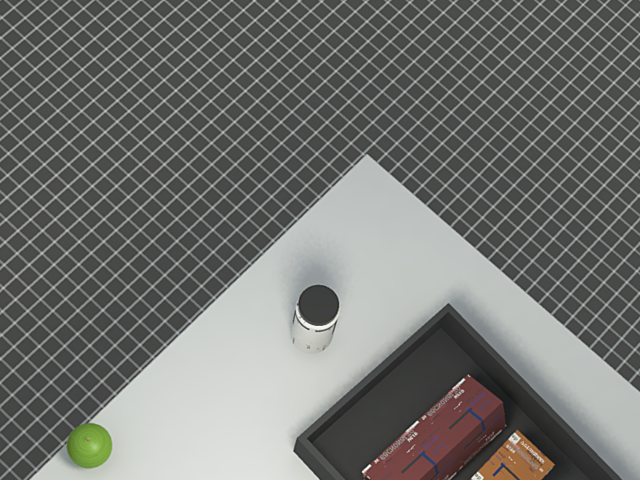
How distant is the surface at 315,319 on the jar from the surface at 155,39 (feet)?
4.3

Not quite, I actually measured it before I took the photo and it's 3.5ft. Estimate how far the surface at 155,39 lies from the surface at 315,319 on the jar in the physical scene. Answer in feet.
3.5

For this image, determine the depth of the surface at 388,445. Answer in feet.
6.1

